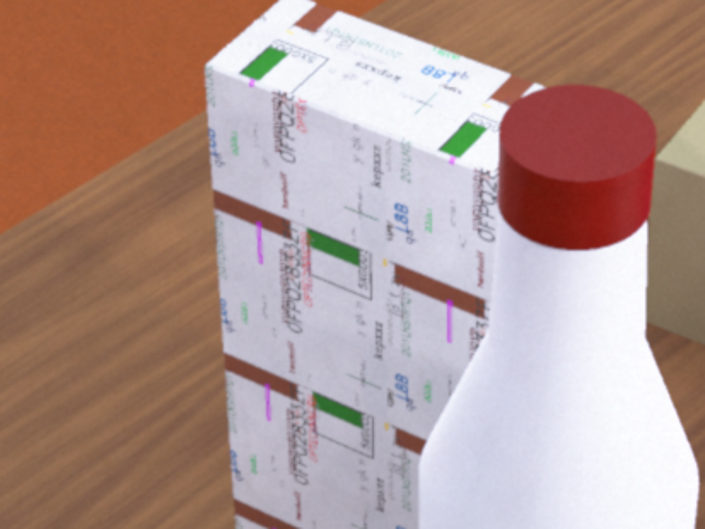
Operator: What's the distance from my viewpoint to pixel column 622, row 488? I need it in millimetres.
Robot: Maybe 511 millimeters.
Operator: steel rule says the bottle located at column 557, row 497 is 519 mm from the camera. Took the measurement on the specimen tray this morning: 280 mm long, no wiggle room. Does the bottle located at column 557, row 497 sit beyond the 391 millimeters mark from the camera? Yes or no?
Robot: yes
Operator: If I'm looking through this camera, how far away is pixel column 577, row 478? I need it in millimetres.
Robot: It's 517 millimeters away.
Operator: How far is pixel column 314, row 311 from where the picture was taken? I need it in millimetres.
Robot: 622 millimeters.
